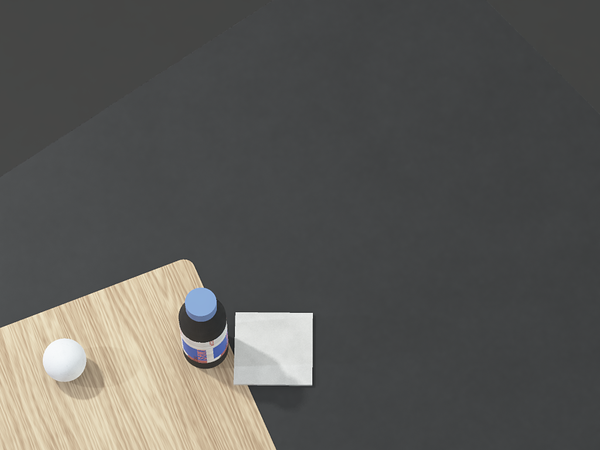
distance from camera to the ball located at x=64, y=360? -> 5.8 ft
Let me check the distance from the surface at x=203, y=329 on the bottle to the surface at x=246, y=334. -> 0.3 ft
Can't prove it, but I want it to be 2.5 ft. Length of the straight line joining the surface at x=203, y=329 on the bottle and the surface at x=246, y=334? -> 0.3 ft
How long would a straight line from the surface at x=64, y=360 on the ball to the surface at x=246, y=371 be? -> 0.6 ft
